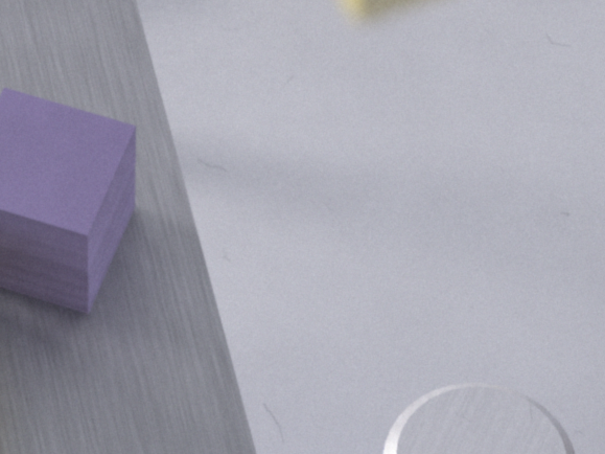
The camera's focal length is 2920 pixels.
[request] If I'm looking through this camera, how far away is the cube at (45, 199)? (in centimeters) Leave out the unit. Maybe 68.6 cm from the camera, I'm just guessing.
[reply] 73.1
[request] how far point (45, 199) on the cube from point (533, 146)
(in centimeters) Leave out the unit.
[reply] 50.4
